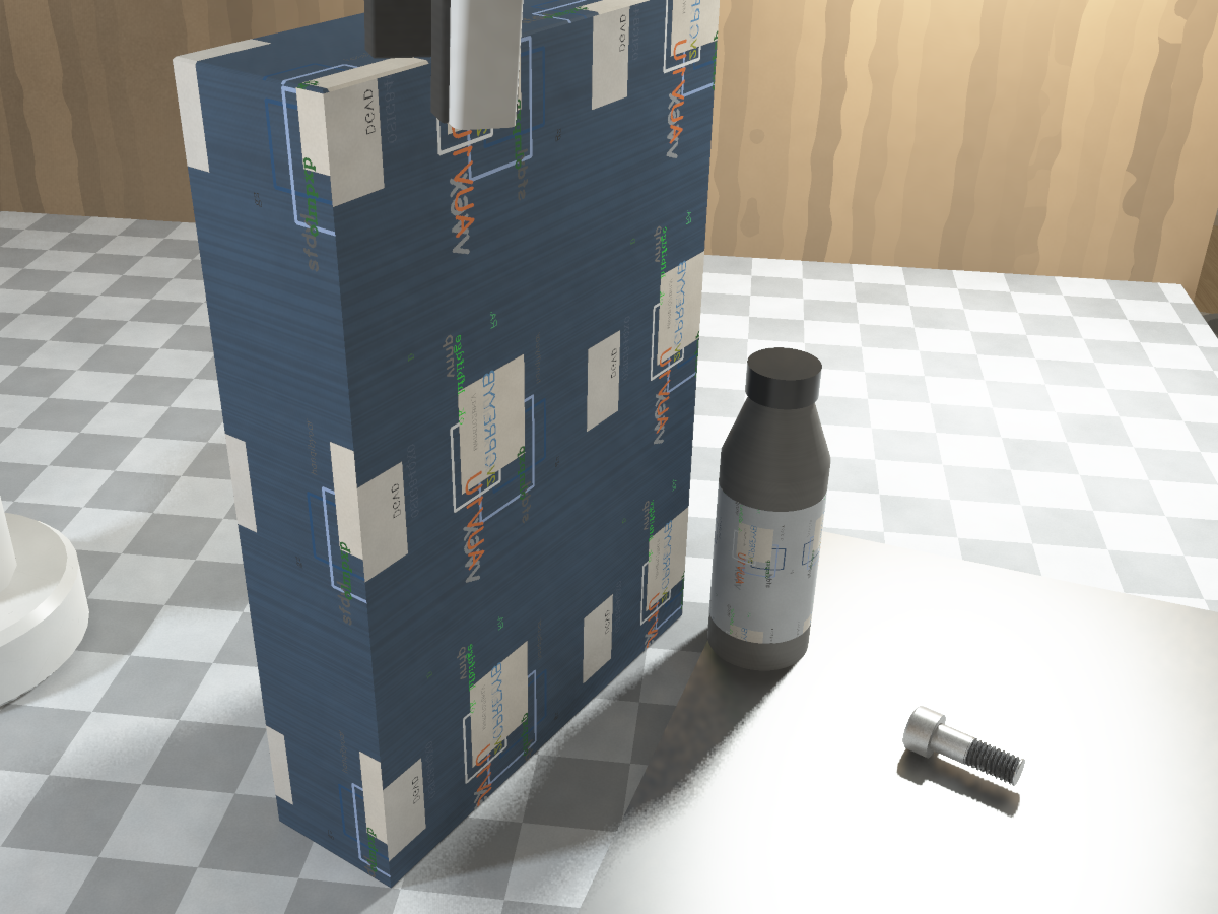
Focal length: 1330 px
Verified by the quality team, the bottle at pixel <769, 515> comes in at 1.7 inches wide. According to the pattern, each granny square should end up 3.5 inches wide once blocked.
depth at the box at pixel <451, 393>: 15.7 inches.
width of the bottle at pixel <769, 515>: 1.7 inches.
